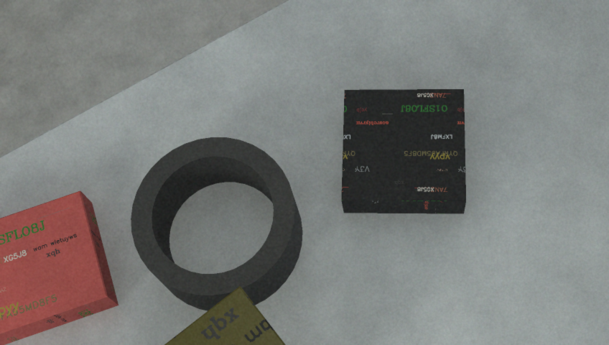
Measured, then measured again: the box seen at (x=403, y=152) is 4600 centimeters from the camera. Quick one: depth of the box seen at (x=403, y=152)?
I think there's been a mix-up: it looks like 61.6 centimeters, not 4600 centimeters.
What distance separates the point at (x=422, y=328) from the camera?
60.3 centimeters
